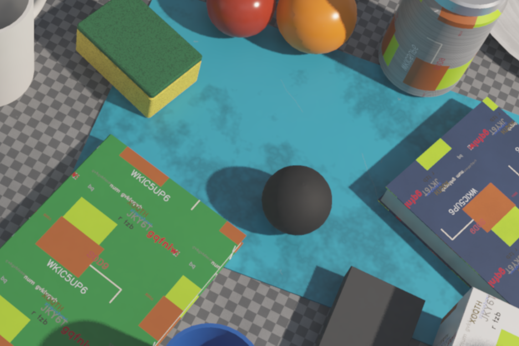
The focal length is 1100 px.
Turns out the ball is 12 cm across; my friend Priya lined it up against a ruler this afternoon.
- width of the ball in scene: 12 cm.
